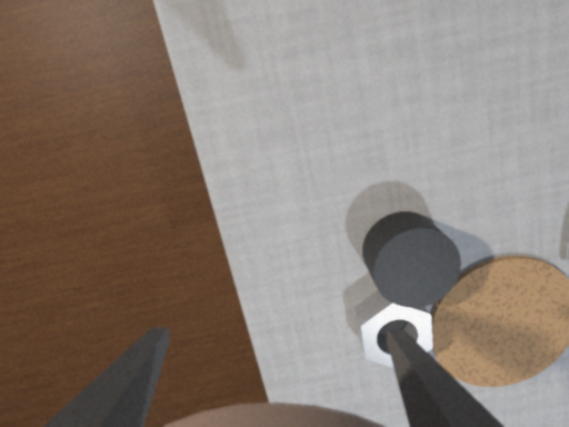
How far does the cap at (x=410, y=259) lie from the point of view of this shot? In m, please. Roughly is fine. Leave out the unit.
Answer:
0.21
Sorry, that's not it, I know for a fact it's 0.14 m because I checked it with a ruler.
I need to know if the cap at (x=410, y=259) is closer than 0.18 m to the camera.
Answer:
yes
